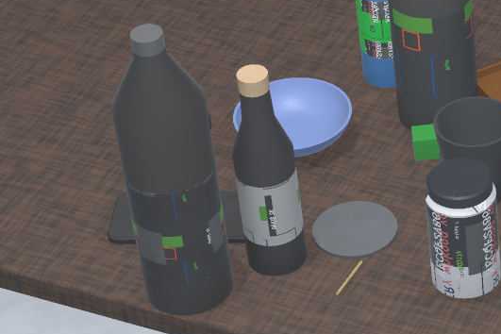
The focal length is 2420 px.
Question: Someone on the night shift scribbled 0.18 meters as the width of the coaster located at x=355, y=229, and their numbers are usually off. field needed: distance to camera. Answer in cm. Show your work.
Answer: Actual size ≈ 8.7 cm
Opposite edges: (312, 230), (397, 230)
Size in the image = 397 − 312 = 85 px
Distance = focal length × actual size ÷ size in the image = 2420 × 8.7 ÷ 85 = 247.7 cm
